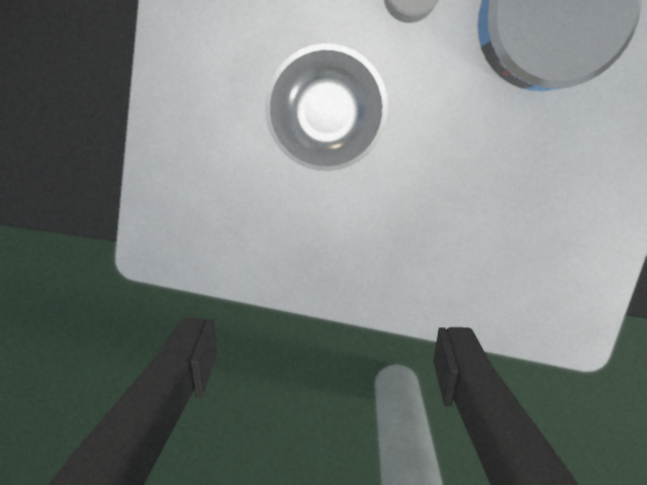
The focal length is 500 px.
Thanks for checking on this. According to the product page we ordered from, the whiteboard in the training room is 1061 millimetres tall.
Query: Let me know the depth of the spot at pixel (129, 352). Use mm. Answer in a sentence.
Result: The camera is separated from the spot at pixel (129, 352) by 1077 millimetres.
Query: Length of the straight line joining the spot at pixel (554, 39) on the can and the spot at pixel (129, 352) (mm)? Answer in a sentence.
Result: The distance from the spot at pixel (554, 39) on the can to the spot at pixel (129, 352) is 1023 millimetres.
